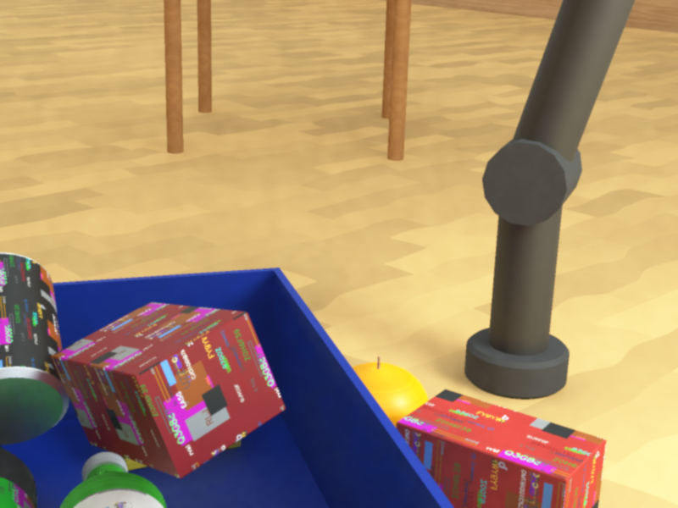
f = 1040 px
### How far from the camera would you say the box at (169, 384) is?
55.7 centimeters

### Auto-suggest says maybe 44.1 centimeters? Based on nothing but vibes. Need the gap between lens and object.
55.7 centimeters

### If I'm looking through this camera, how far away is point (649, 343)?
103.9 centimeters

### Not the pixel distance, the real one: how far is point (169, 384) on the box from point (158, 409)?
1.4 centimeters

